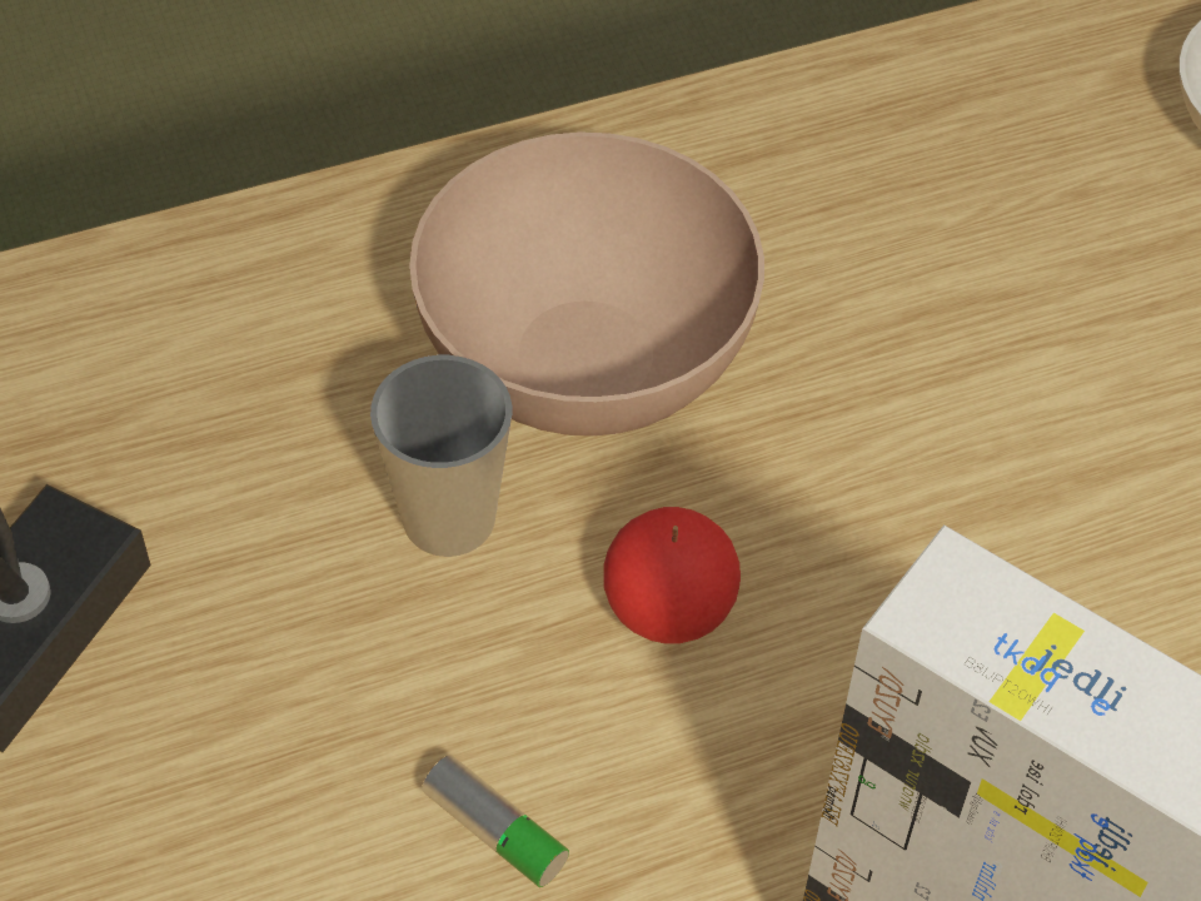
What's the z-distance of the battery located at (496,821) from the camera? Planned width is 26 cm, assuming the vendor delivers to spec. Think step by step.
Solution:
Actual span ≈ 2.0 cm
Edges: (480, 838), (509, 802)
Apparent span = √((509 − 480)² + (838 − 802)²) = 46 px
Focal length ≈ 2180 px
Depth = focal length × actual span / apparent span = 2180 × 2.0 / 46 = 94.8 cm
